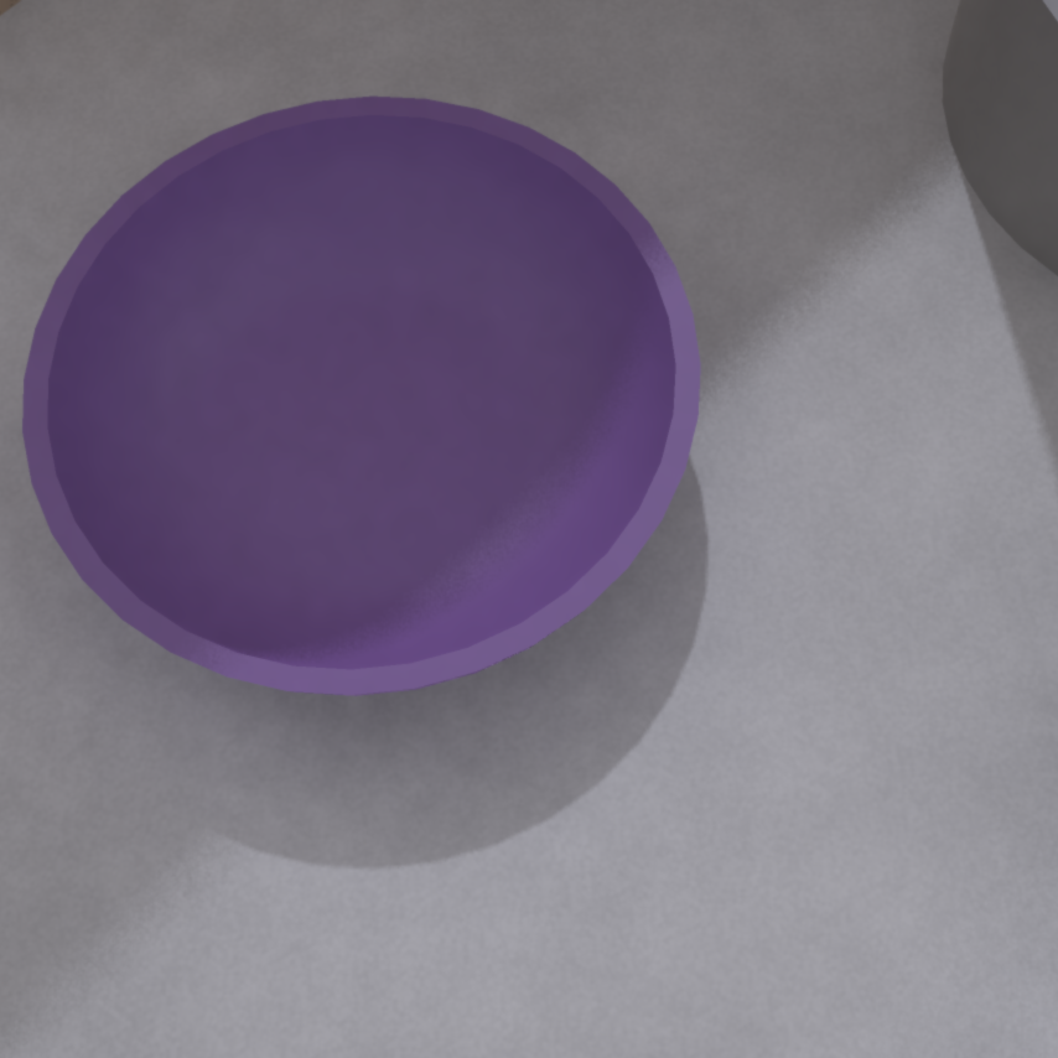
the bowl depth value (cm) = 23
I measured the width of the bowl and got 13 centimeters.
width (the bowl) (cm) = 13
